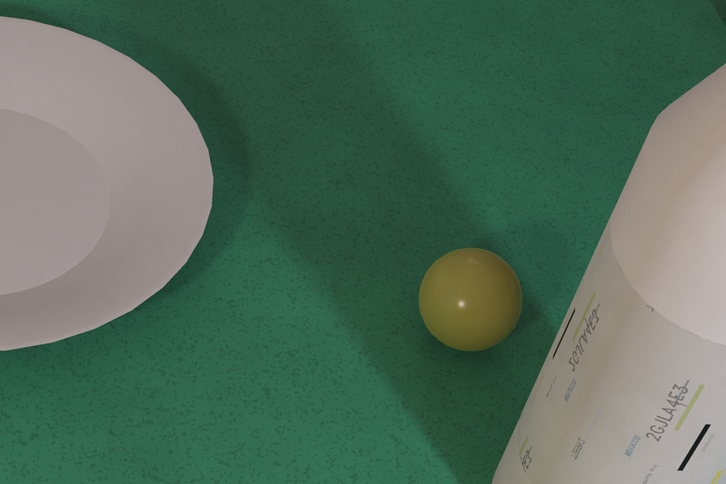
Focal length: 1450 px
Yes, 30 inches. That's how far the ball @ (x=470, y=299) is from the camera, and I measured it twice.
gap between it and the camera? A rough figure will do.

30 inches, going by the figure you gave.

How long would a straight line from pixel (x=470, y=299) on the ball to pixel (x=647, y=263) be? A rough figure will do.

I get 8 inches.

